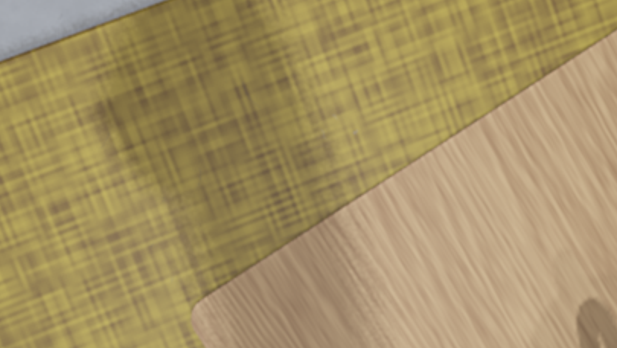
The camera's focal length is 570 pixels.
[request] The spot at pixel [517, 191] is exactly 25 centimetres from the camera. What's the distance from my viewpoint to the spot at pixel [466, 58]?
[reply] That's 24.5 centimetres.
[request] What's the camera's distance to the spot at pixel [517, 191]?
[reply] The answer is 25 centimetres.
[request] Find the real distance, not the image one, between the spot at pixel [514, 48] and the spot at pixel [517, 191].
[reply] Straight line: 6.1 centimetres.
